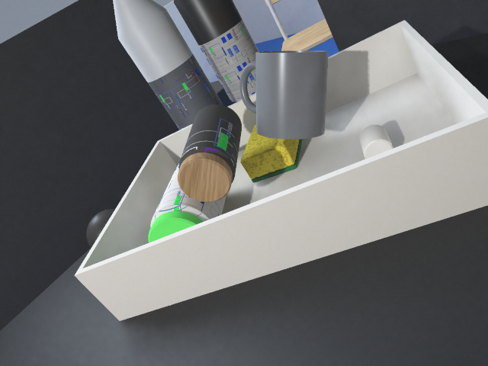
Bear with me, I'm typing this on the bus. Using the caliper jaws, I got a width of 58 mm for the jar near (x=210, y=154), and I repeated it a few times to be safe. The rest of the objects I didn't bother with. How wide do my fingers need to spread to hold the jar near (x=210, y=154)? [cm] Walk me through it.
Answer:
Actual size ≈ 5.8 cm, as given
Answer: 5.8 cm
